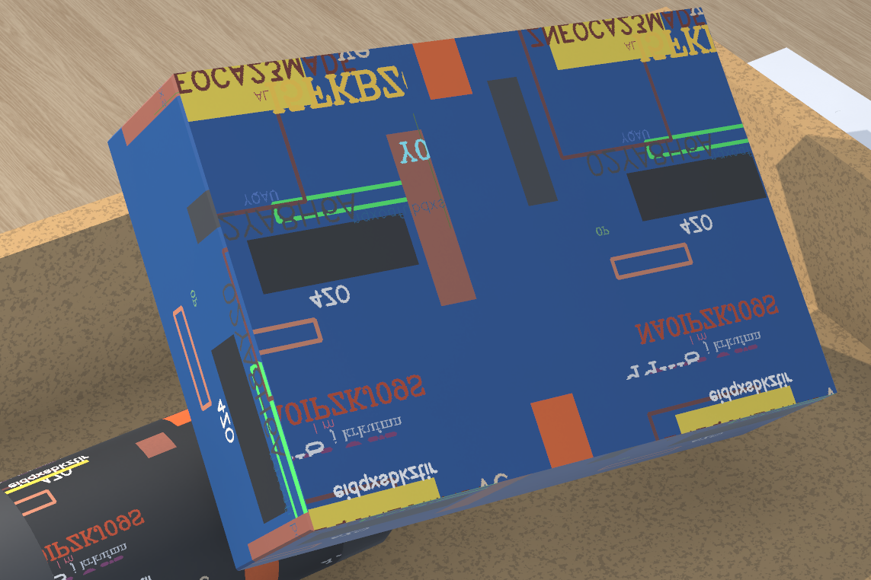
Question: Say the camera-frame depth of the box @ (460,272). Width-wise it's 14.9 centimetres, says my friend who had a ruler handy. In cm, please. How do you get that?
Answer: Real size = 14.9 cm (your figure)
Edges: (411, 43), (532, 490)
Size in pixels = √((532 - 411)² + (490 - 43)²) = 463 px
Focal length ≈ 2260 px
Depth = focal length × real size / size in pixels = 2260 × 14.9 / 463 = 72.7 cm
